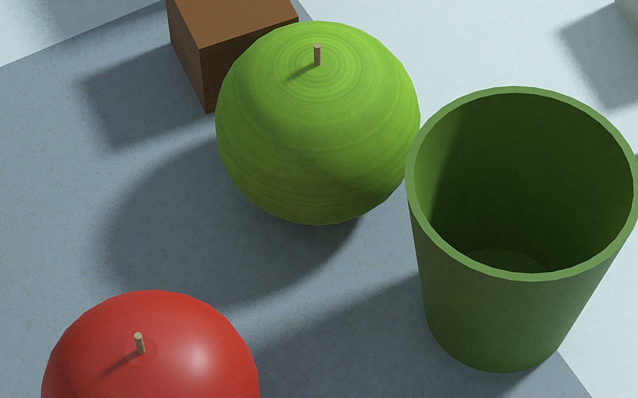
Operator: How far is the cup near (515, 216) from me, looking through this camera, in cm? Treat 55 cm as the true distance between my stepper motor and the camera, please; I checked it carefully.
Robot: around 55.4 cm
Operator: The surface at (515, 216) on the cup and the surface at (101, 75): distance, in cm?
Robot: around 18.8 cm
